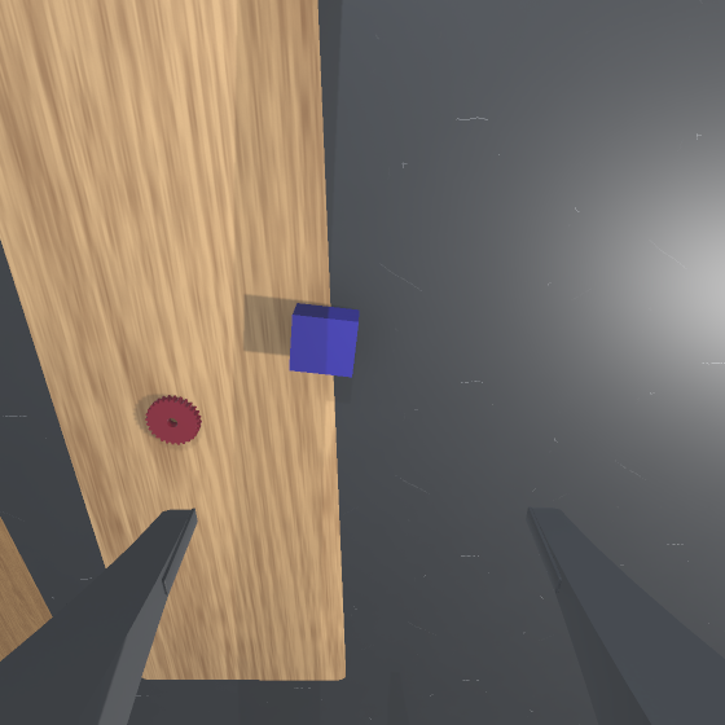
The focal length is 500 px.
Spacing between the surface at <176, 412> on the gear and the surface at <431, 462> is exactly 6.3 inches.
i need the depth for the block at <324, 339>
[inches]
10.2

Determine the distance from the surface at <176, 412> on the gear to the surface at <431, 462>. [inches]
6.3

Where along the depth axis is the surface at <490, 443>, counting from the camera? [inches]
12.2

